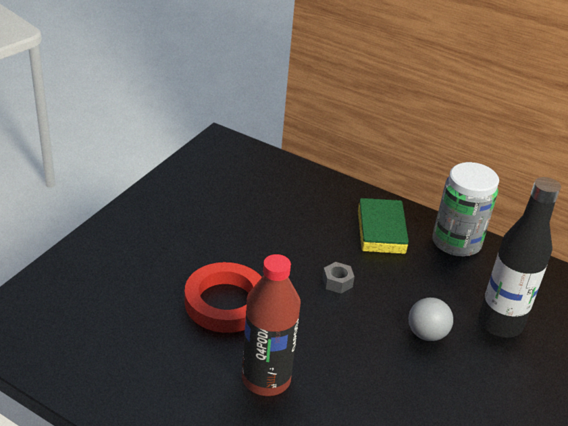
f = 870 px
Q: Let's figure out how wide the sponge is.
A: Maybe 0.068 meters.
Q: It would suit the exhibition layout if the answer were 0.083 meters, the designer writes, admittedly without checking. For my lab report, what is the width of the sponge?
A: Approximately 0.068 meters.
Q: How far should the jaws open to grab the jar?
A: My estimate is 0.071 meters.
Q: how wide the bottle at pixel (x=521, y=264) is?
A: My estimate is 0.058 meters.
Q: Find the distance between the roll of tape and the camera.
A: The camera is 1.222 meters from the roll of tape.
